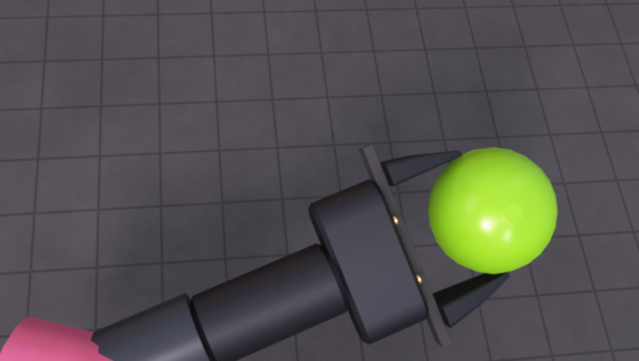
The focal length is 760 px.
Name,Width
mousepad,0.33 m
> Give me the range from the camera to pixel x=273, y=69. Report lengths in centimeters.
61.8
